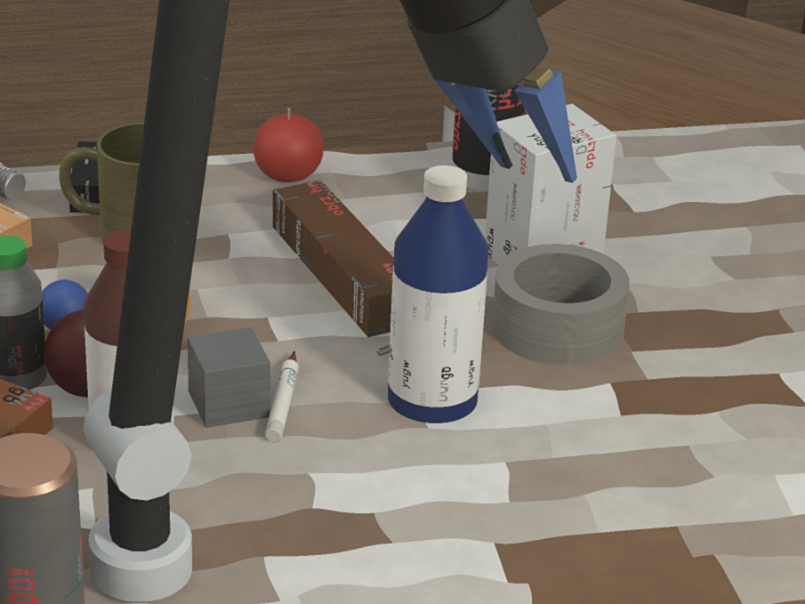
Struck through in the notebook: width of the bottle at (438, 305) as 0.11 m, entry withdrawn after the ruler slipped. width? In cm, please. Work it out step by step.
Distance from the camera ~ 151.1 cm
Opposite edges: (392, 292), (485, 296)
Apparent span = sqrt((485 - 392)**2 + (296 - 292)**2) = 93 px
Focal length ~ 2090 px
True span = distance from the camera * apparent span / focal length = 151.1 * 93 / 2090 = 6.7 cm
